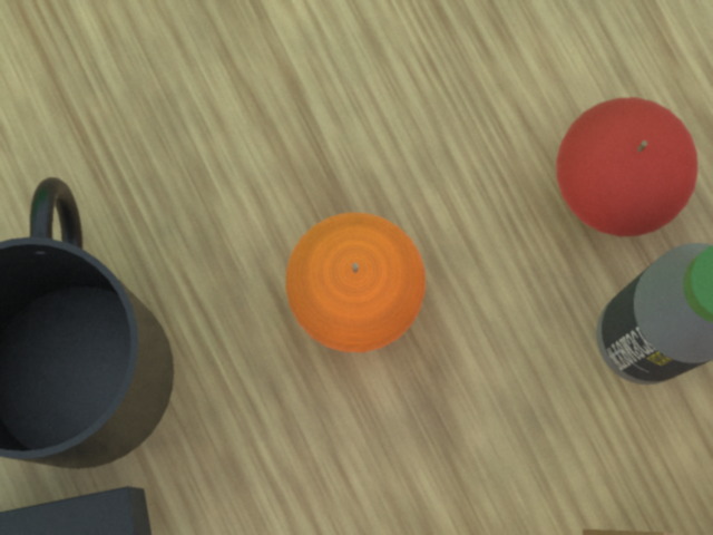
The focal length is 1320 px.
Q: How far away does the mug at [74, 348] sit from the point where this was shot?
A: 25.2 inches
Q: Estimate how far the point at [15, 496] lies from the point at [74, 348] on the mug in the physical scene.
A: 3 inches
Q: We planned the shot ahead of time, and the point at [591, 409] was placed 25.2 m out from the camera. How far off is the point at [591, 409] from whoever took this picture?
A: I think there's been a mix-up: it looks like 25.2 inches, not 25.2 m.
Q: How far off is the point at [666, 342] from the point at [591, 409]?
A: 4.3 inches
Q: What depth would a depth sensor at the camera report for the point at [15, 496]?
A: 24.9 inches
